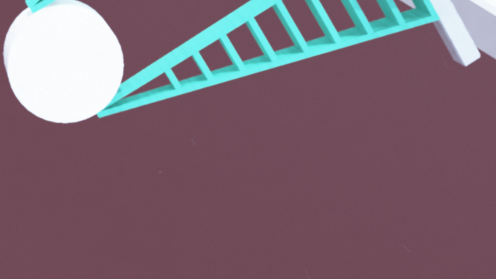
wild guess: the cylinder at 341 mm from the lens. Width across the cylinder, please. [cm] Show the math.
Distance from the camera ≈ 44.0 cm
Opposite edges: (9, 78), (118, 43)
Span in the image = √((118 − 9)² + (78 − 43)²) = 114 px
Focal length ≈ 1580 px
True span = distance from the camera × span in the image / focal length = 44.0 × 114 / 1580 = 3.2 cm
